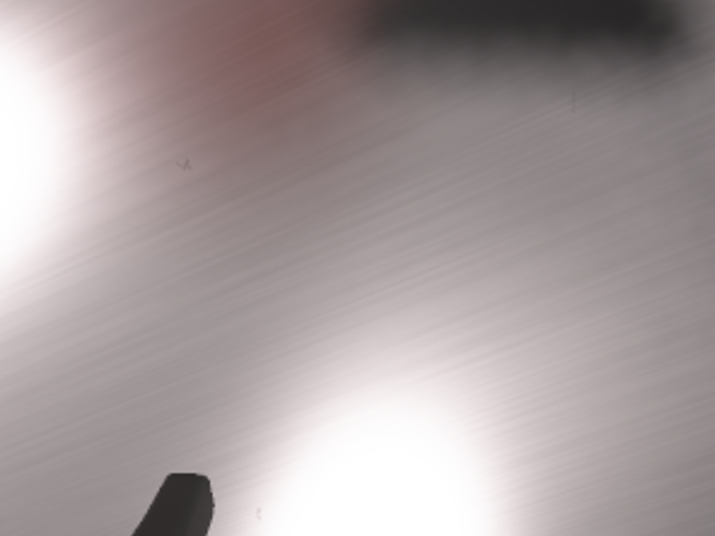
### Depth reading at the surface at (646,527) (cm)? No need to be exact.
Along the camera's viewing axis, the surface at (646,527) is 24 centimeters out.

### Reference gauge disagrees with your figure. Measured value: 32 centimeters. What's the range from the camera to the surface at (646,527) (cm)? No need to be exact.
The range from the camera to the surface at (646,527) is 32 centimeters.

